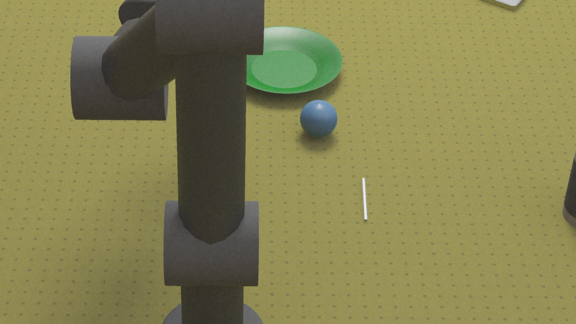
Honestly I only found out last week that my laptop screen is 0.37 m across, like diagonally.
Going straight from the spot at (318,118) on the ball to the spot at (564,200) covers 0.35 m.
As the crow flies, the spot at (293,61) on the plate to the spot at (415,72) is 0.18 m.
